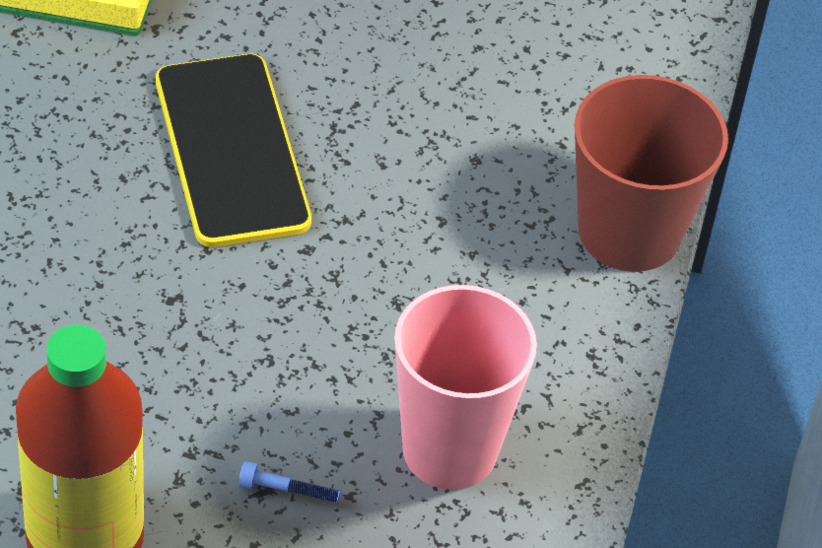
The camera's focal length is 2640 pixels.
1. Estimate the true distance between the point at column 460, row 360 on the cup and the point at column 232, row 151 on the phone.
The vector from the point at column 460, row 360 on the cup to the point at column 232, row 151 on the phone has a length of 0.23 meters.
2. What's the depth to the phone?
The z-distance from the camera to the phone is 1.65 meters.
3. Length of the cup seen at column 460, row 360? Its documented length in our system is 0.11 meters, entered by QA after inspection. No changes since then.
The span of the cup seen at column 460, row 360 along its longest direction is 0.11 meters.
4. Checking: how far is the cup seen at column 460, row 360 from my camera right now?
Along the camera's viewing axis, the cup seen at column 460, row 360 is 1.39 meters out.
